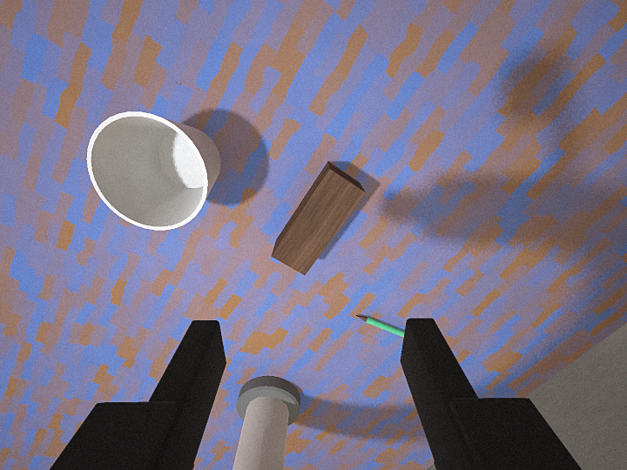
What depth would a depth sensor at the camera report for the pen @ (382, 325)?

36.9 cm.

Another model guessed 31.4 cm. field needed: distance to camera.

36.9 cm.

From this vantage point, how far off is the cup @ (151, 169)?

28.3 cm.

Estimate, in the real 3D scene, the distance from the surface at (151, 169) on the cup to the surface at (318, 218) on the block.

16.8 cm.

